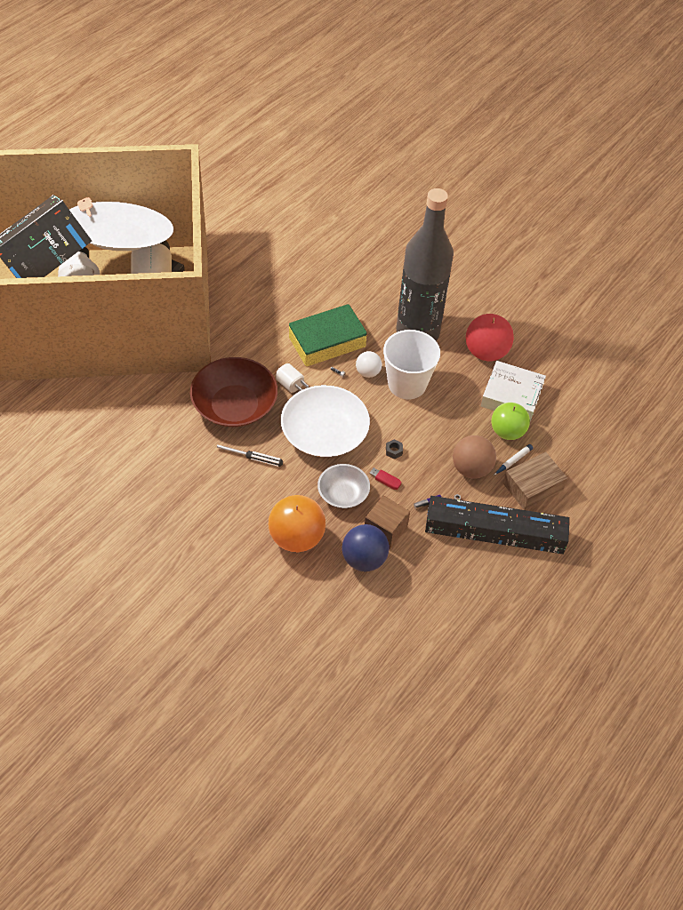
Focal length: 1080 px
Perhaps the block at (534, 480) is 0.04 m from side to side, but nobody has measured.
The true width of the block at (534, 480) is 0.08 m.
